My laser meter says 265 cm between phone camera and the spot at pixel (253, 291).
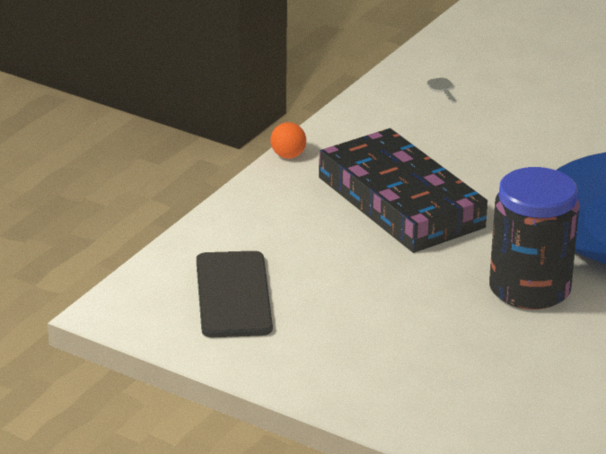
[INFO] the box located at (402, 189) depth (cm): 279
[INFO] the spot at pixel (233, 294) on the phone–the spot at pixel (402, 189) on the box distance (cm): 29
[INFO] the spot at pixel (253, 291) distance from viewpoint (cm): 265
